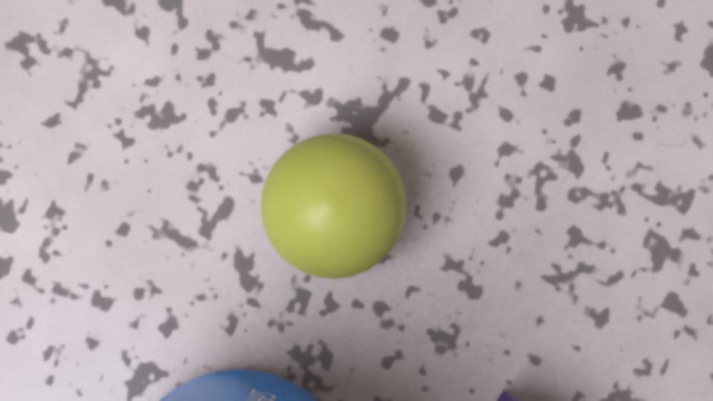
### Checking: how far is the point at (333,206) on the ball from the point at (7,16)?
Roughly 126 millimetres.

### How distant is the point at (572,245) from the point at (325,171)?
Around 87 millimetres.

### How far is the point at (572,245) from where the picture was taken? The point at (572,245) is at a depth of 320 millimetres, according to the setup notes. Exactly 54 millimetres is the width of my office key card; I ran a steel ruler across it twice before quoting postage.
It's 320 millimetres away.

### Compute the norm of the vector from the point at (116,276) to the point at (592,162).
It comes to 151 millimetres.

